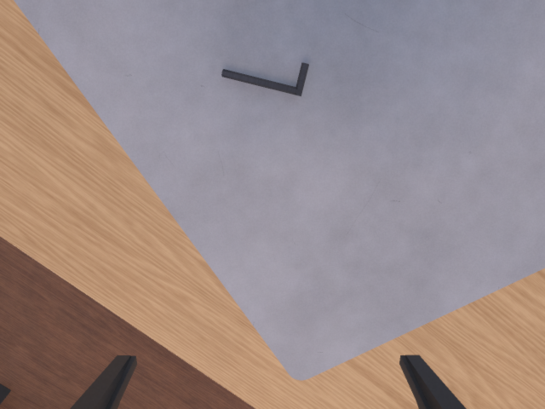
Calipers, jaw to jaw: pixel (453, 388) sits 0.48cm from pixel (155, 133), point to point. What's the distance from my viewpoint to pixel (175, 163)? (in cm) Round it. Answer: 23cm
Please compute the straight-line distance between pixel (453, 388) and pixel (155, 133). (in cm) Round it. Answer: 0.48cm can't be right. It looks like about 28cm.
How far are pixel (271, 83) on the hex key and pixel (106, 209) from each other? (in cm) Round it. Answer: 13cm
